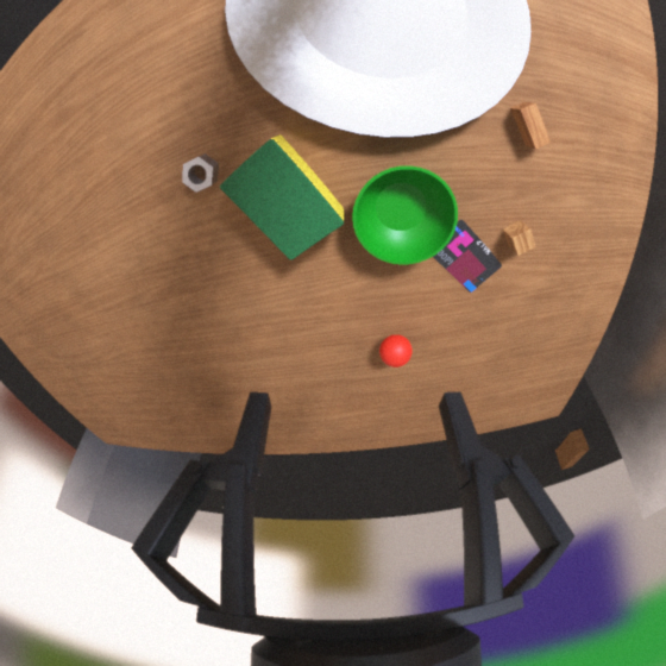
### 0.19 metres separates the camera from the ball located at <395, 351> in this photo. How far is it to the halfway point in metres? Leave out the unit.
0.095

